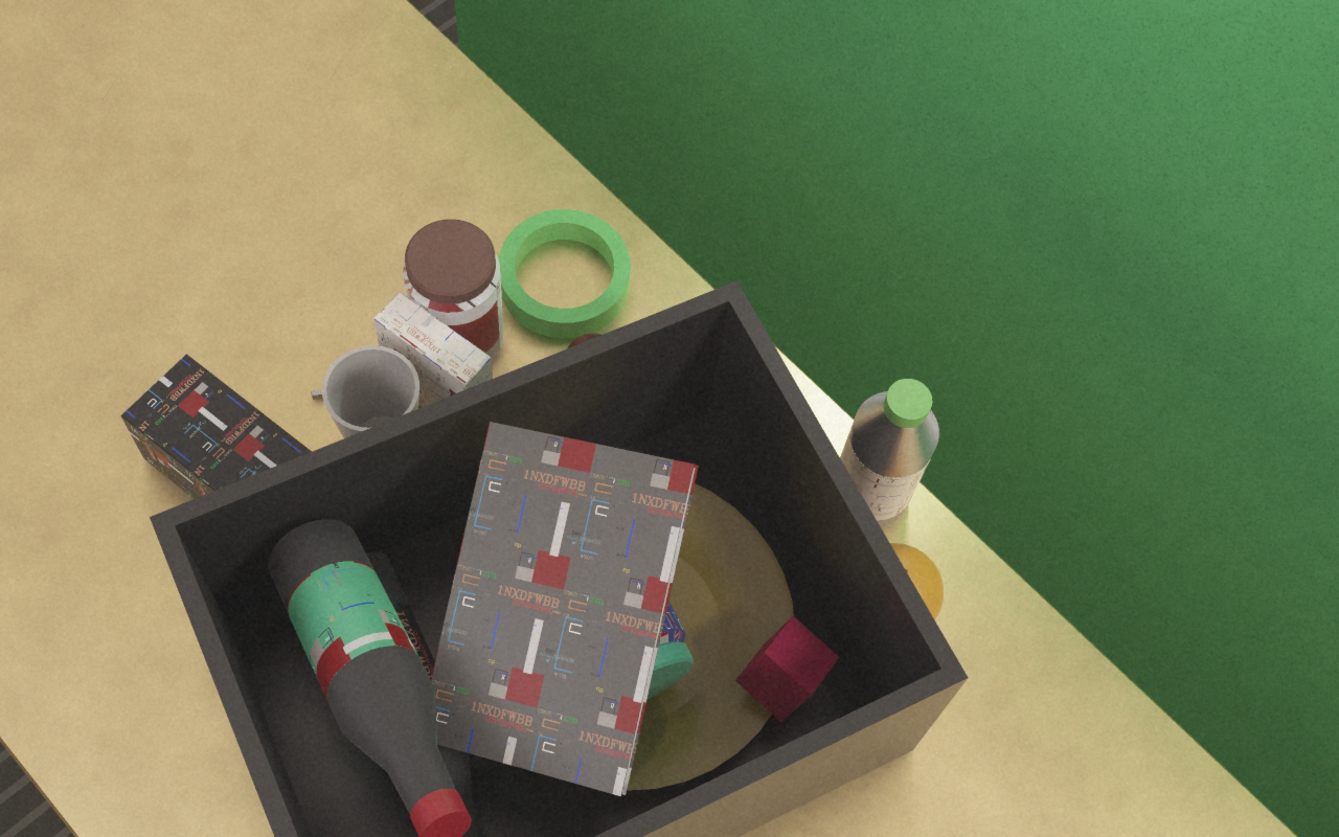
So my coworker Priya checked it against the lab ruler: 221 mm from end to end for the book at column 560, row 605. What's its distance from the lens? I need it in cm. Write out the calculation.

Real span = 22.1 cm (as stated)
Endpoints: (521, 767), (593, 443)
Span in pixels = √((593 − 521)² + (767 − 443)²) = 332 px
Focal length ≈ 1650 px
Depth = focal length × real span ÷ span in pixels = 1650 × 22.1 ÷ 332 = 109.8 cm
